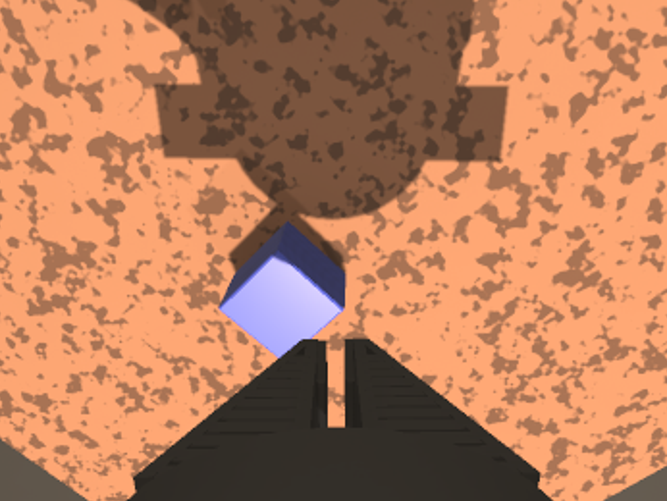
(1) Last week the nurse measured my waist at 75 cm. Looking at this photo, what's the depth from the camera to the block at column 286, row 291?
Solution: Roughly 17.7 cm
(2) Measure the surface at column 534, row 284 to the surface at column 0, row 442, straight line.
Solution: Roughly 22.9 cm
